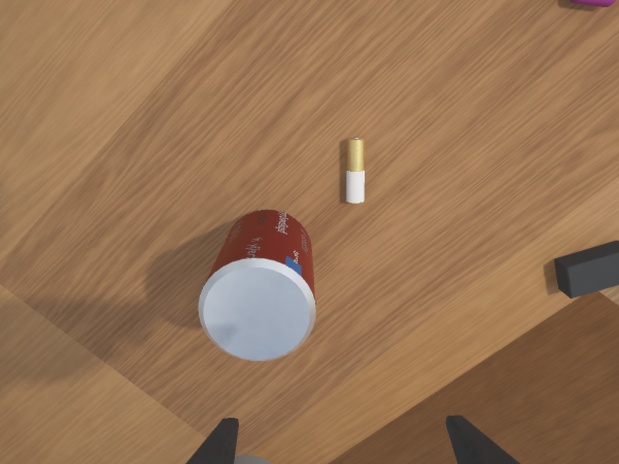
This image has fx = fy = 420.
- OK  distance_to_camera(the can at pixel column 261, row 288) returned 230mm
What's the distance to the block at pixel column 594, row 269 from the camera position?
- 321mm
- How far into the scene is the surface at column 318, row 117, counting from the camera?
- 297mm
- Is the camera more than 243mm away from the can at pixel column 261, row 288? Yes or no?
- No
